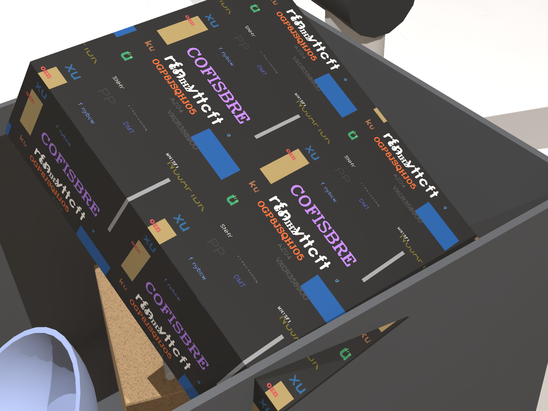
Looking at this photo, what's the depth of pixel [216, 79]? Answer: The depth is 45.3 cm.
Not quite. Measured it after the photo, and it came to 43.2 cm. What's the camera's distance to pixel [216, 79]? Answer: No need to estimate: it's 43.2 cm.
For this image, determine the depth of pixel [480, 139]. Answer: Depth: 50.4 cm.
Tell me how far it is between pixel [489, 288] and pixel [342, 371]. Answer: 9.1 cm
